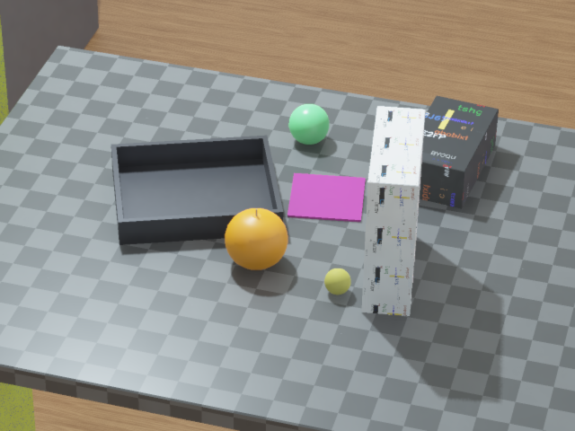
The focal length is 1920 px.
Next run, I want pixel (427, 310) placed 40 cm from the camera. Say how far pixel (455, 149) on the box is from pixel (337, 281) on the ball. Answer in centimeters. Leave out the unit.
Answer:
30
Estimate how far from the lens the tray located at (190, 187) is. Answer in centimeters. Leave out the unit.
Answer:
260
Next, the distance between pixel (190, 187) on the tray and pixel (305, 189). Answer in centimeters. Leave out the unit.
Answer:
15
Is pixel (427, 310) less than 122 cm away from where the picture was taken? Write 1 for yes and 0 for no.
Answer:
0
